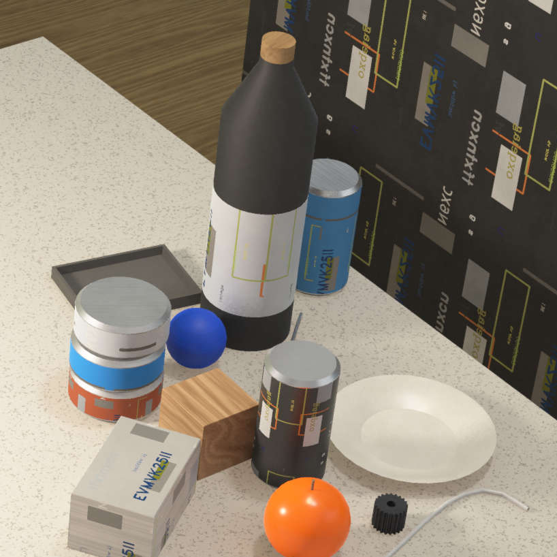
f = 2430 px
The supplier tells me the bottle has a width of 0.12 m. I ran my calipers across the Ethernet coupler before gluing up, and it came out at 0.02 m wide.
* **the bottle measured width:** 0.12 m
